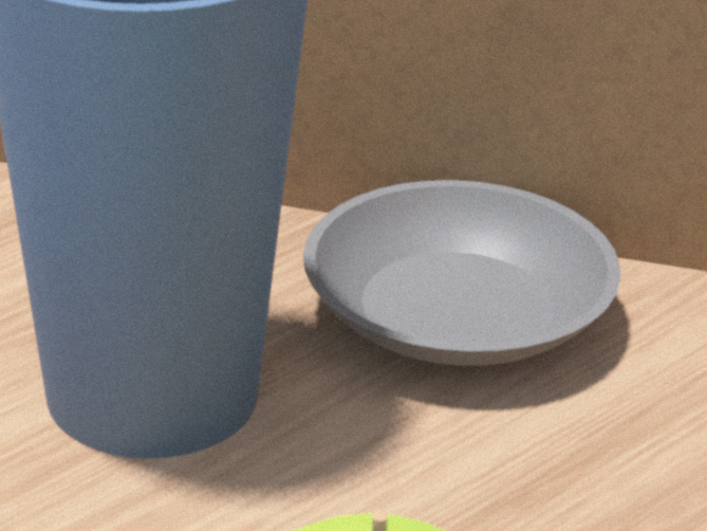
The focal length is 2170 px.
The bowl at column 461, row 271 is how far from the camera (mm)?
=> Roughly 536 millimeters.
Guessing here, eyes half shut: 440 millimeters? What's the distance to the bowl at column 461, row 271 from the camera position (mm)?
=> Roughly 536 millimeters.
